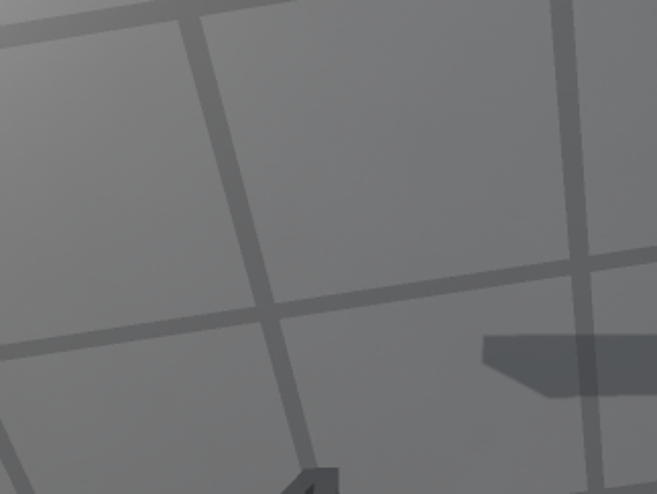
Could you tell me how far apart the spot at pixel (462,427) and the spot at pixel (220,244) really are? Somewhere around 6 centimetres.
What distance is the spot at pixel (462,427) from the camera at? That's 18.3 centimetres.
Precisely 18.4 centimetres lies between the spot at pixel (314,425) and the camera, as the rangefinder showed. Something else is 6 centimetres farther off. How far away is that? That would be 24.4 centimetres.
